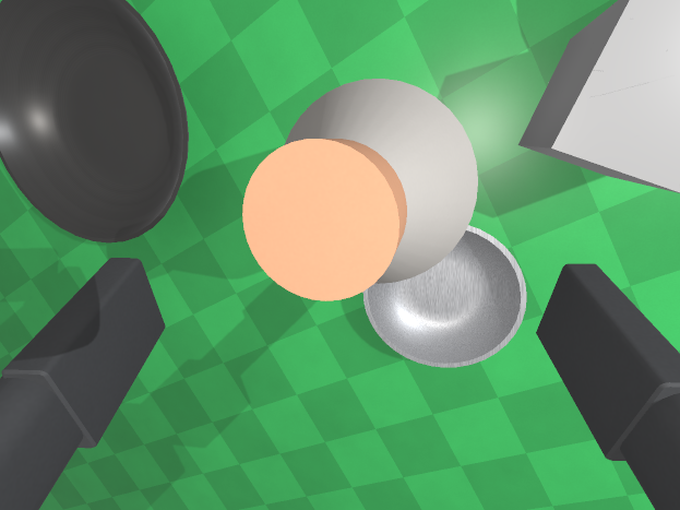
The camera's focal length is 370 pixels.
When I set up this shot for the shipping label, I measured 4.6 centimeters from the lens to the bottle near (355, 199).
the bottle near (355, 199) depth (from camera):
4.6 centimeters
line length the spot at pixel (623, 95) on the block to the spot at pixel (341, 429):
19.7 centimeters
